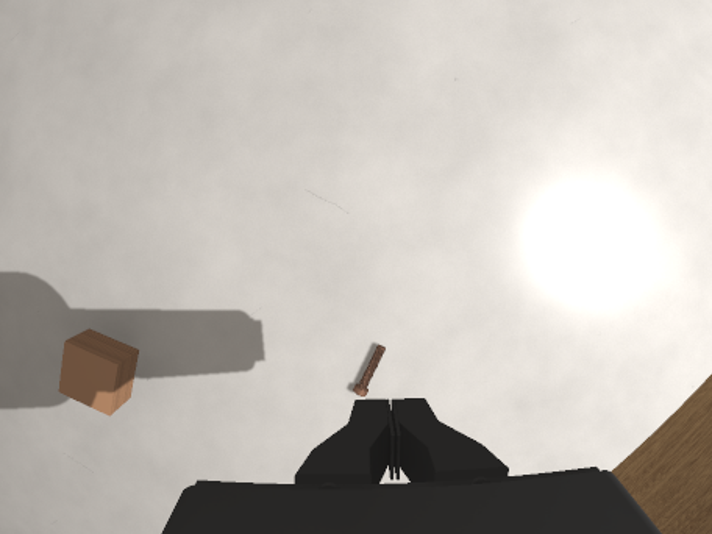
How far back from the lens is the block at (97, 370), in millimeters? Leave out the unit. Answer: 238
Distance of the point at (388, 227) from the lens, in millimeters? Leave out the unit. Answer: 250
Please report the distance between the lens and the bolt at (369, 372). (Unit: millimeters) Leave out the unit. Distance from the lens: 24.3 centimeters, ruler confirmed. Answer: 243
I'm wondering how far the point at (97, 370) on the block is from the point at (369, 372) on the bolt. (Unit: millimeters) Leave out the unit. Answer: 139
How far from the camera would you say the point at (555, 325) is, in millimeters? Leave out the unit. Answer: 243
